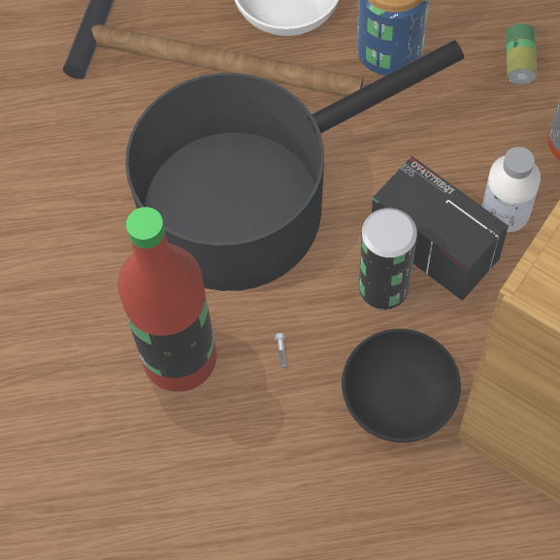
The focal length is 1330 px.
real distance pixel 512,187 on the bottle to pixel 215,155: 33 centimeters.
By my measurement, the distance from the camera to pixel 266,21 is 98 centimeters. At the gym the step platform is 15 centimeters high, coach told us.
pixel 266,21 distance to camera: 98 centimeters.
